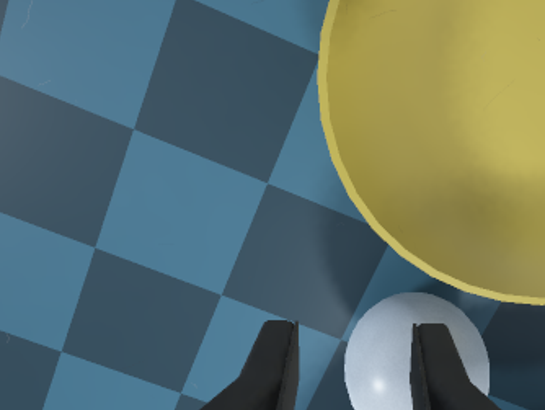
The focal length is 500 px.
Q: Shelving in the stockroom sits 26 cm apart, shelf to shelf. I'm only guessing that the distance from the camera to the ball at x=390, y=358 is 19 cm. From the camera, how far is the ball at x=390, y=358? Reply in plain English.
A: 18.1 cm, roughly.
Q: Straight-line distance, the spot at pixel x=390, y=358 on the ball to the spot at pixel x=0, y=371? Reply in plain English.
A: My estimate is 19 cm.
